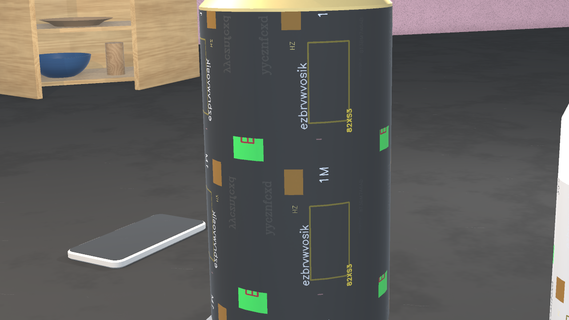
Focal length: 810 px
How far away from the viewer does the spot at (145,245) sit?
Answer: 32.3 inches
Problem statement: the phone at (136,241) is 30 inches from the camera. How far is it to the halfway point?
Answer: 15 inches
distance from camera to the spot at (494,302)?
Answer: 24.6 inches
